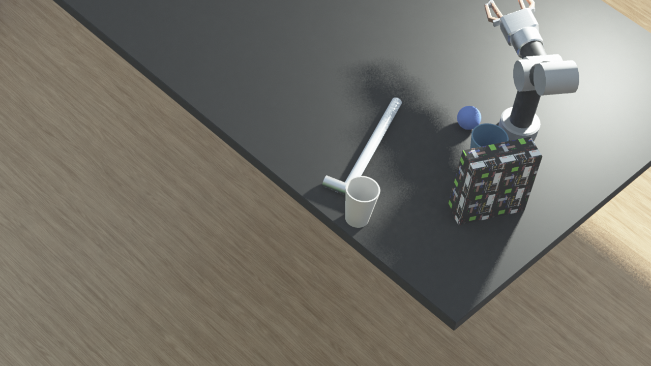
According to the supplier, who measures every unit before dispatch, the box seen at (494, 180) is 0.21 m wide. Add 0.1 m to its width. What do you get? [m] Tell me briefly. It works out to 0.31 m.
